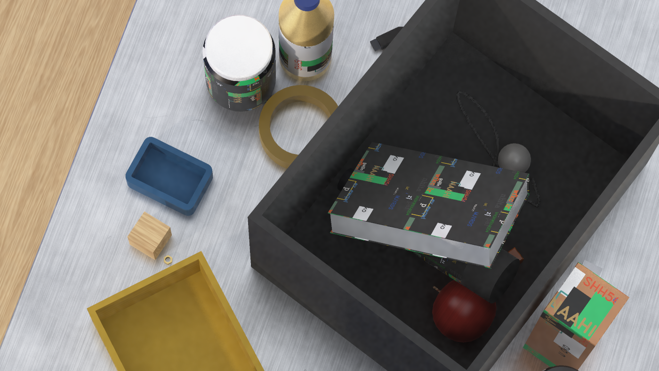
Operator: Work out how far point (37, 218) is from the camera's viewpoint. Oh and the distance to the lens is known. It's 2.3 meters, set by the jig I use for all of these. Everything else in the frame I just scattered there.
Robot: 2.3 meters
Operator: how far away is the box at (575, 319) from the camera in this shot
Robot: ~1.56 meters
